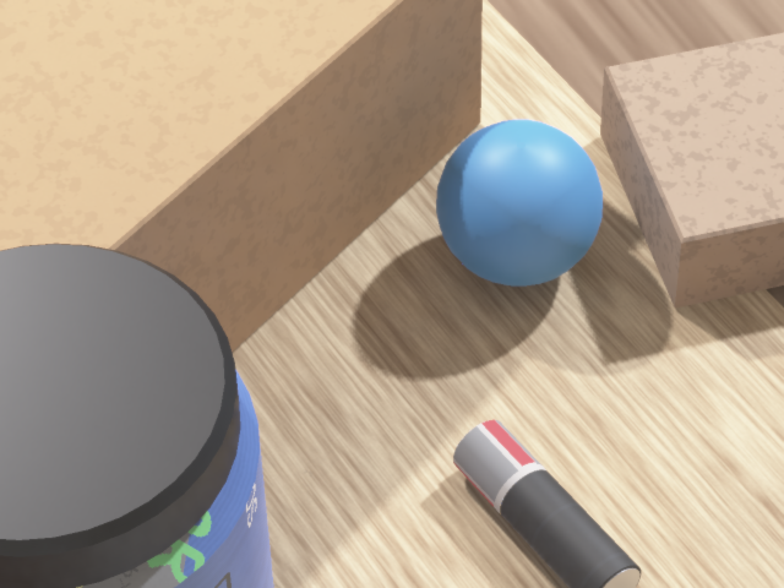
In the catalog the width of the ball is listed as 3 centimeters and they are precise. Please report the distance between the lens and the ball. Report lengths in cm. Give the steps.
Actual span ≈ 3.0 cm (given)
Endpoints: (460, 261), (577, 144)
Apparent span = sqrt((577 - 460)^2 + (261 - 144)^2) = 165 px
Focal length ≈ 2540 px
Depth = focal length * actual span / apparent span = 2540 * 3.0 / 165 = 46.2 cm
